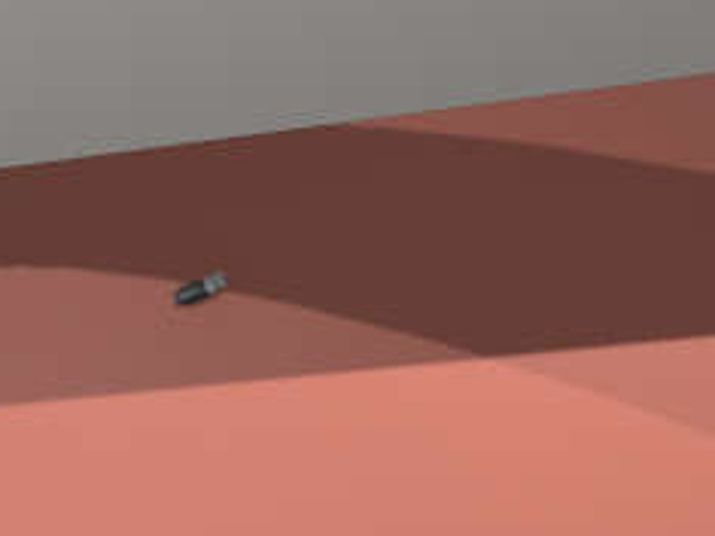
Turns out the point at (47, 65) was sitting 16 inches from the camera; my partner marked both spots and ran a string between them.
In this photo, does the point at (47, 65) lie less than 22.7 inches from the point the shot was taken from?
Yes.
